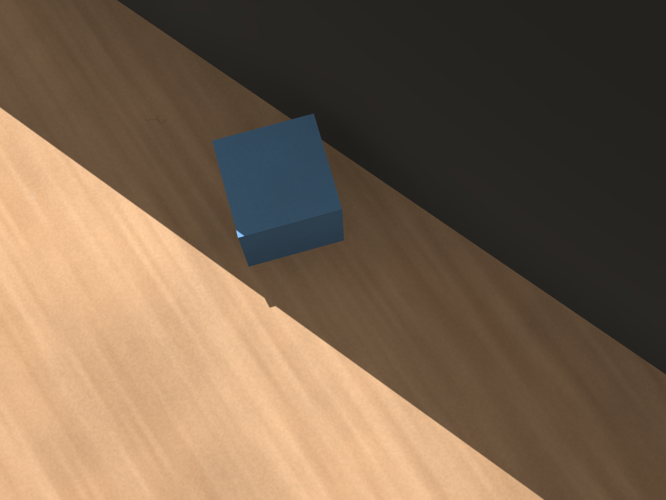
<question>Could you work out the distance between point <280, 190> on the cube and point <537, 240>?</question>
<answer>2.6 inches</answer>
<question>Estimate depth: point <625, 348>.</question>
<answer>11.5 inches</answer>
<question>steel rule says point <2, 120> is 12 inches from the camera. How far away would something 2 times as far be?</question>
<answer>24 inches</answer>
